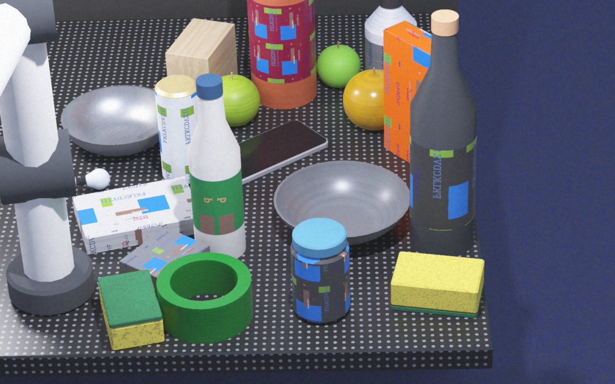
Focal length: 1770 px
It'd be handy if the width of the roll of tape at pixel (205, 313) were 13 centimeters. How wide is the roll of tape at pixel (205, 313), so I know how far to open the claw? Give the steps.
Depth ~ 196.0 cm
Edges: (158, 300), (252, 295)
Apparent size = sqrt((252 - 158)**2 + (300 - 295)**2) = 94 px
True size = depth * apparent size / focal length = 196.0 * 94 / 1770 = 10.4 cm
